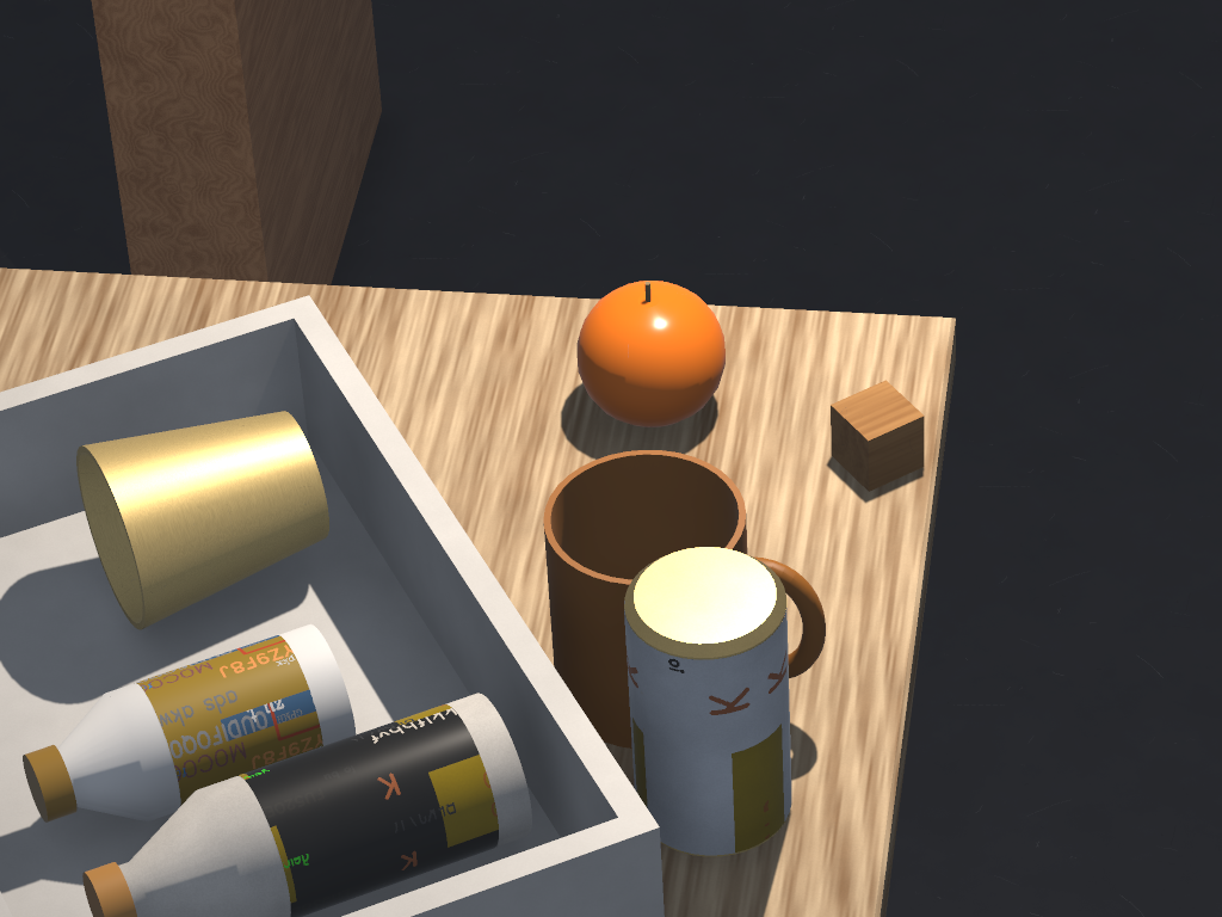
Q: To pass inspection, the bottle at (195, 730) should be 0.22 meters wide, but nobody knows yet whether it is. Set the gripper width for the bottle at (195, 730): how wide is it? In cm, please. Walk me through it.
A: Depth ≈ 189.2 cm
Edge pixels: (165, 672), (204, 786)
Size in pixels = √((204 - 165)² + (786 - 672)²) = 120 px
Focal length ≈ 4510 px
Physical size = depth · size in pixels / focal length = 189.2 · 120 / 4510 = 5.0 cm
